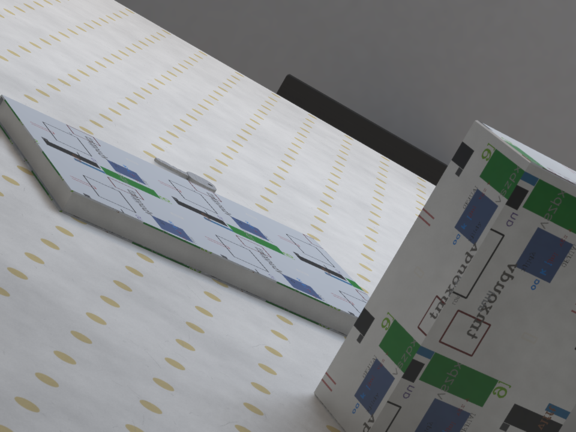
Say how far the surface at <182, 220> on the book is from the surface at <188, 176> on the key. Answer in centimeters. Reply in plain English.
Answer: Roughly 20.5 cm.
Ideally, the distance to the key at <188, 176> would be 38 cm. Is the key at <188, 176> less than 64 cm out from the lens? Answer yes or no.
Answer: no
